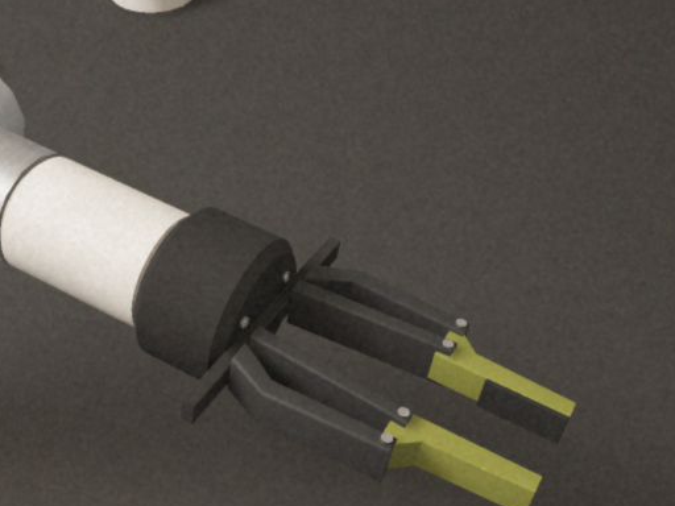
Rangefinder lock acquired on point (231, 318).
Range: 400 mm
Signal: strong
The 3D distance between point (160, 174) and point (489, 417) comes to 329 mm.
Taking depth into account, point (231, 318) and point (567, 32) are 691 mm apart.
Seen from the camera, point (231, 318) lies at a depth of 400 mm.
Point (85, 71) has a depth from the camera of 916 mm.
